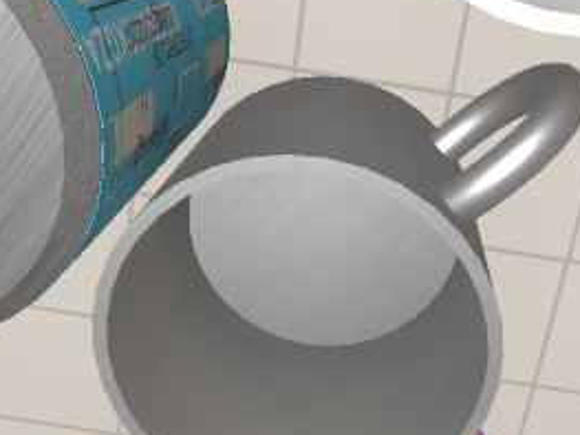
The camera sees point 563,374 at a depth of 25 cm.
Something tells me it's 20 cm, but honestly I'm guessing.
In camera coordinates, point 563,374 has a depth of 25 cm.
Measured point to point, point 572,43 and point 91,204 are 14 cm apart.
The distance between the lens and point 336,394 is 22 cm.
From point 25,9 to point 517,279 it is 17 cm.
